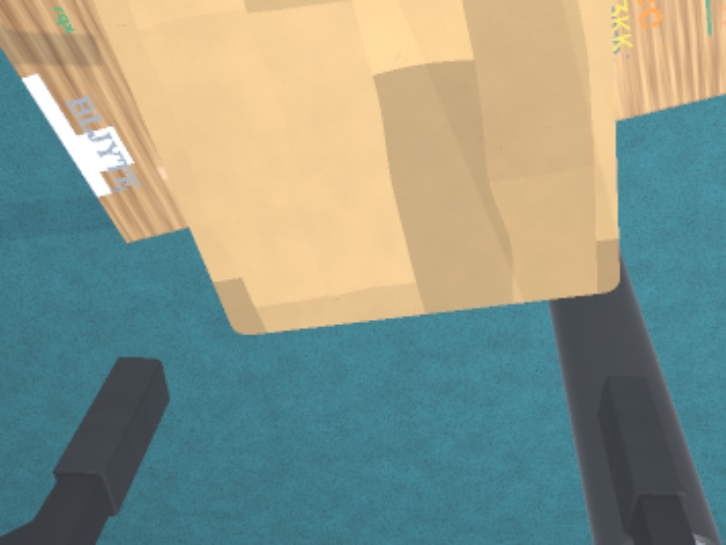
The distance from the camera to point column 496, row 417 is 161.1 cm.
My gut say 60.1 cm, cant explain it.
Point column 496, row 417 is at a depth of 161.1 cm.
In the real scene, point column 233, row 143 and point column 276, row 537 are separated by 177.7 cm, point to point.
